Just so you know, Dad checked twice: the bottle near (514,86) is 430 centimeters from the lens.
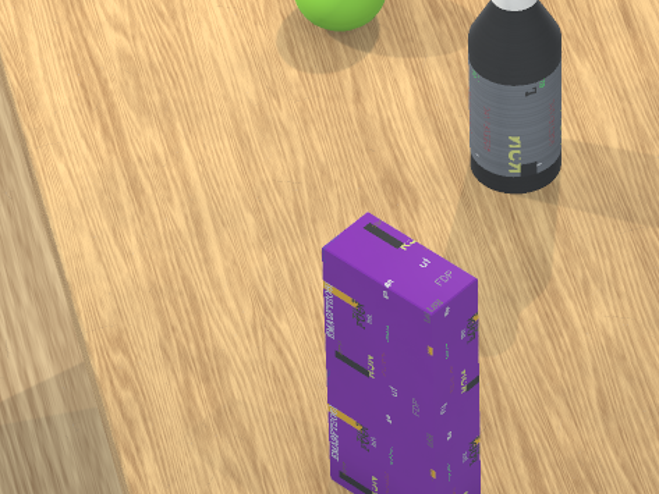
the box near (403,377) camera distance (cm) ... 404
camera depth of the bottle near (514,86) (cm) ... 430
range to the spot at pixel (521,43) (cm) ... 428
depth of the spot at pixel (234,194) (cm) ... 438
